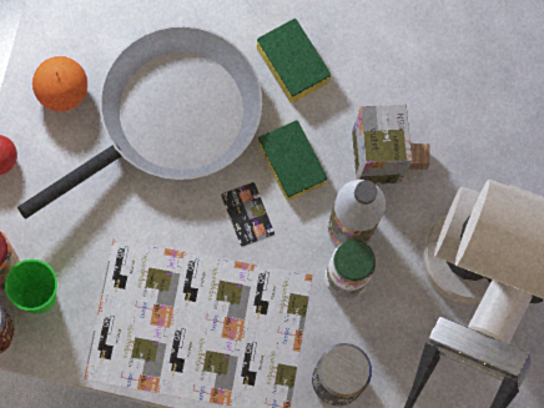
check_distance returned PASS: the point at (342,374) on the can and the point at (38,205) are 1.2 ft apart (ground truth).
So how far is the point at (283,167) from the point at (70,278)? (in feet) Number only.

0.9

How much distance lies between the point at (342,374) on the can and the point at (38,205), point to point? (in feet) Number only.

1.2

